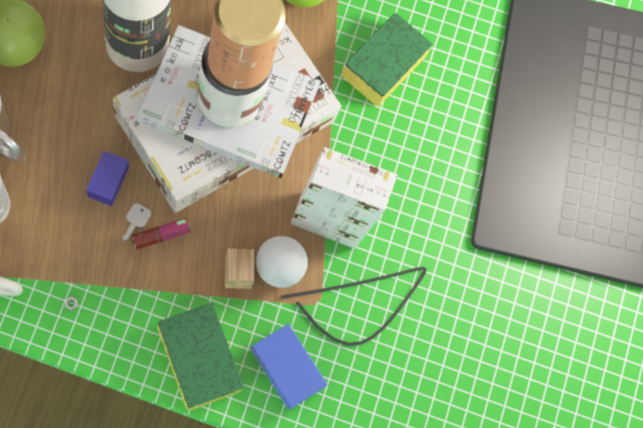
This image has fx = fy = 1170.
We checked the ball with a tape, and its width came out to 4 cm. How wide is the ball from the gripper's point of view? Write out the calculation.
True size = 4.0 cm (as stated)
So the width is 4.0 cm.
